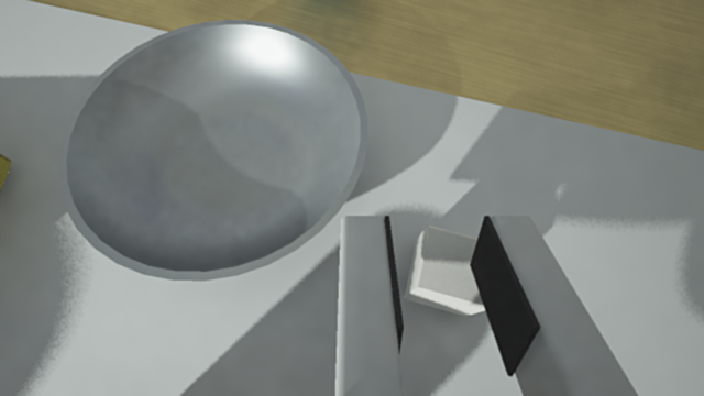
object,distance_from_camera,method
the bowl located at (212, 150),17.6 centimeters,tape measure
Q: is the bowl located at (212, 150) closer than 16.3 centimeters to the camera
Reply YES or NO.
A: NO
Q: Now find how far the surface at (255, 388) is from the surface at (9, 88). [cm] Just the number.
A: 20.9
